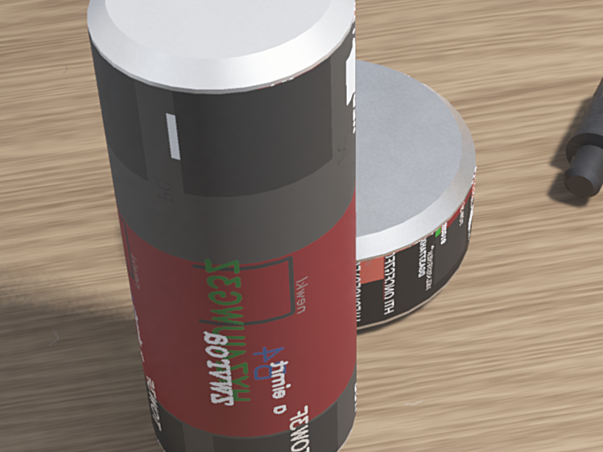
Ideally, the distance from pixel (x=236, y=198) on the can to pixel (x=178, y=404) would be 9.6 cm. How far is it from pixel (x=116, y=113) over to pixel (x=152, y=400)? roughly 9.5 cm
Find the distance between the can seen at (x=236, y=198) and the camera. roughly 28.8 cm
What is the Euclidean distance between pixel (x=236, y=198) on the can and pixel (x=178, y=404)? roughly 7.3 cm
